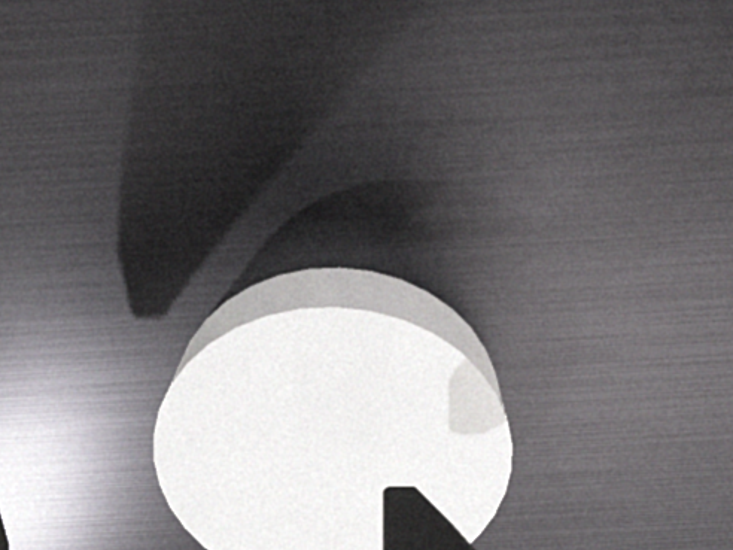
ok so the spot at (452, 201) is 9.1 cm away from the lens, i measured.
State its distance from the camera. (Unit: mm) 91 mm
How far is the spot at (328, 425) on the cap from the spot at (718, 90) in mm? 59 mm
